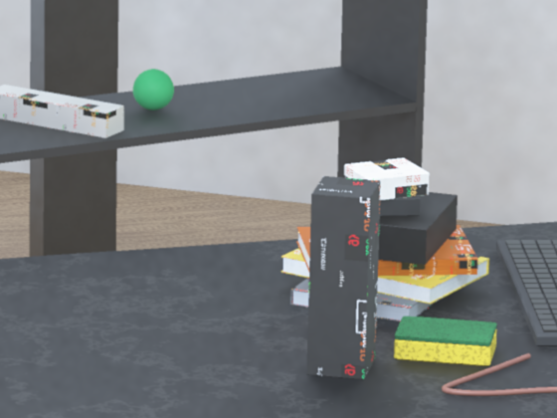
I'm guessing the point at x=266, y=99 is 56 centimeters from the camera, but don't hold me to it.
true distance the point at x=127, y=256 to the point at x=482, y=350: 55 centimeters.
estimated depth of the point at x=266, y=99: 544 centimeters.
